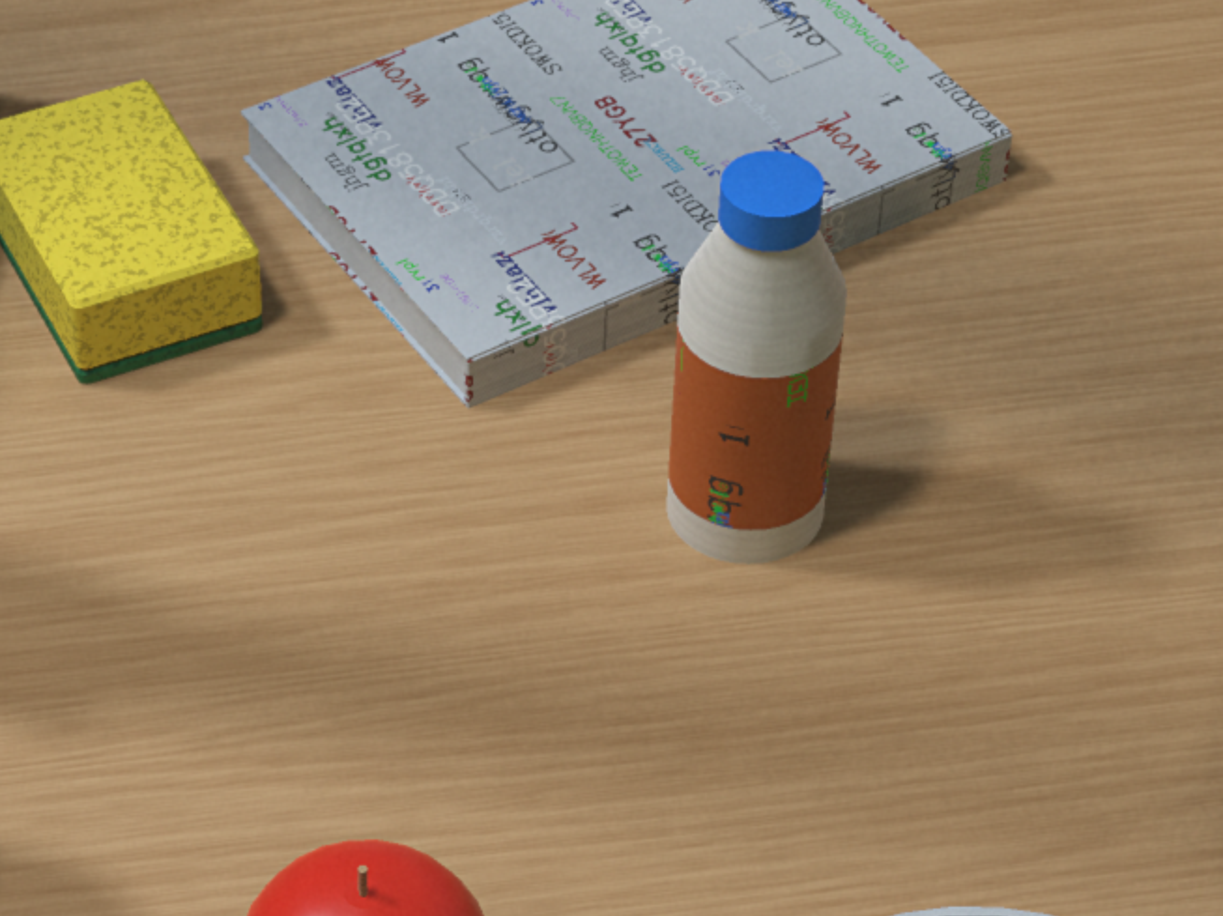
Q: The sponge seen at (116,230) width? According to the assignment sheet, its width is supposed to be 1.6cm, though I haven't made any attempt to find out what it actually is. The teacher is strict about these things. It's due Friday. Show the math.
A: Distance from the camera ≈ 119.7 cm
Edge pixels: (22, 284), (210, 176)
Span in the image = √((210 - 22)² + (284 - 176)²) = 217 px
Focal length ≈ 3610 px
Real span = distance from the camera × span in the image / focal length = 119.7 × 217 / 3610 = 7.2 cm
